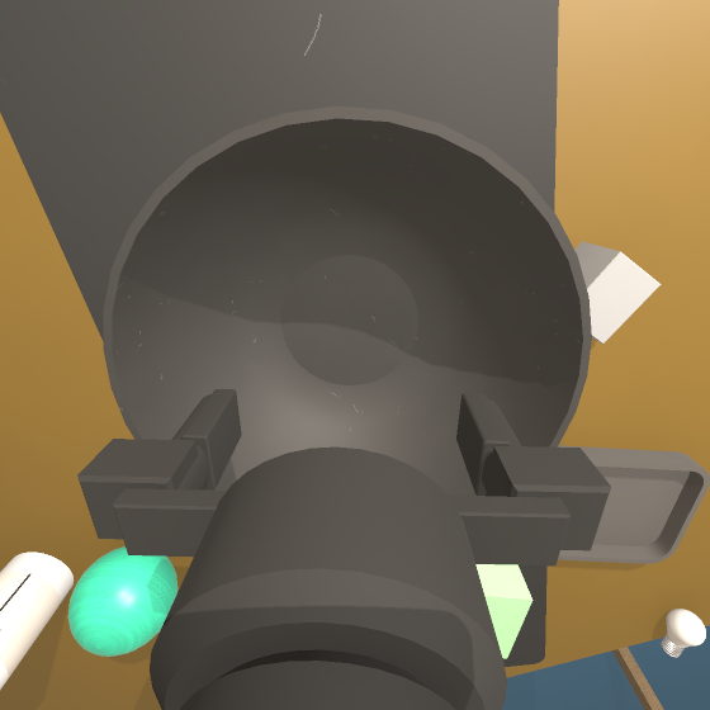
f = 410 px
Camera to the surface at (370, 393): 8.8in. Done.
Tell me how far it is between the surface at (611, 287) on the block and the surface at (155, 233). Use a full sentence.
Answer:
The segment joining the surface at (611, 287) on the block and the surface at (155, 233) has a length of 7.1in.
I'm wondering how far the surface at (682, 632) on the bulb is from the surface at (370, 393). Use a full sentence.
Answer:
The Euclidean distance from the surface at (682, 632) on the bulb to the surface at (370, 393) measures 11.4in.
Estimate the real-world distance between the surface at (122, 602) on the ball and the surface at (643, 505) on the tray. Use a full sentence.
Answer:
The vector from the surface at (122, 602) on the ball to the surface at (643, 505) on the tray has a length of 12.6in.
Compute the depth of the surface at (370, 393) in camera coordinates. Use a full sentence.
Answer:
Seen from the camera, the surface at (370, 393) lies at a depth of 8.8in.
